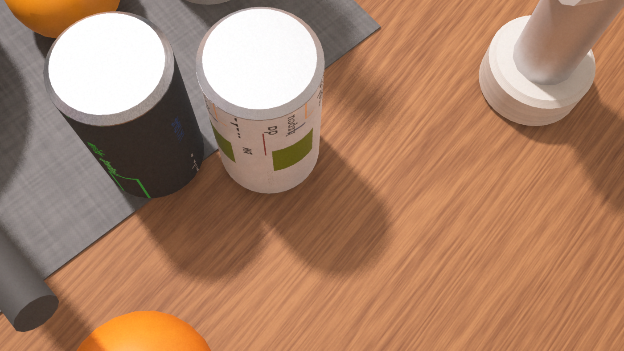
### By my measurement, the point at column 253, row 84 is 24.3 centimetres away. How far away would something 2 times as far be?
48.6 centimetres.

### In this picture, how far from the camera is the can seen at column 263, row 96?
24.1 centimetres.

